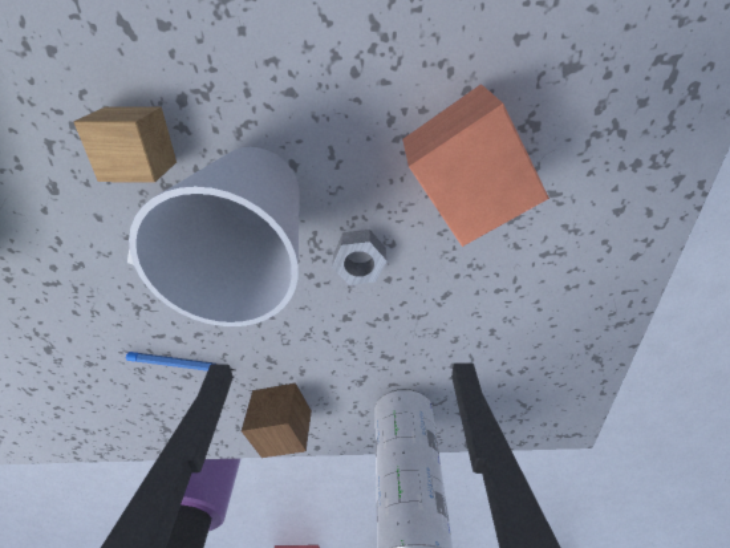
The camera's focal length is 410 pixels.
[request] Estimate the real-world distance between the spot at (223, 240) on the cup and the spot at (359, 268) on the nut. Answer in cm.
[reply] 9.1 centimeters
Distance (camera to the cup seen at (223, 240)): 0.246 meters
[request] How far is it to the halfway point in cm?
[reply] 12.3 centimeters
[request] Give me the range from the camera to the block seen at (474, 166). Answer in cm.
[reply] 20 centimeters
